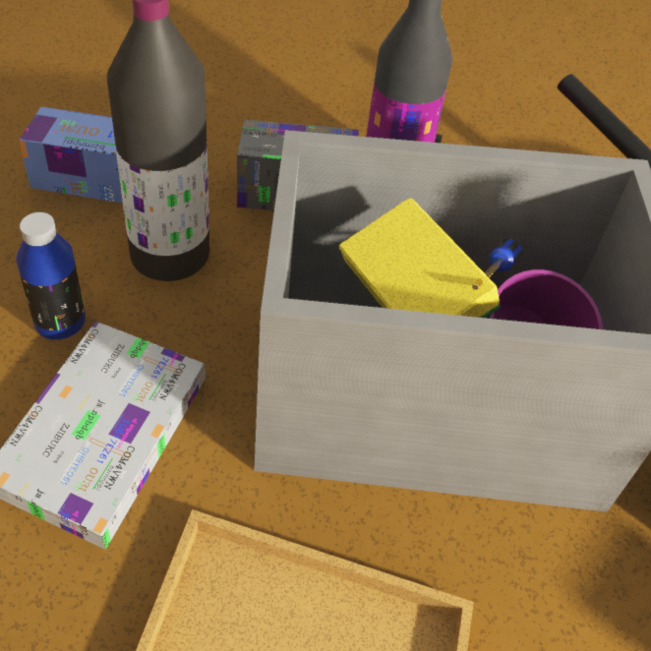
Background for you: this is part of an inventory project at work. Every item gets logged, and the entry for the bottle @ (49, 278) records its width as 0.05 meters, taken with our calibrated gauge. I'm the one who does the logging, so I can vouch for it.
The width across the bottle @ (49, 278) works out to 0.05 meters.
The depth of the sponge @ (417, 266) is 0.621 meters.
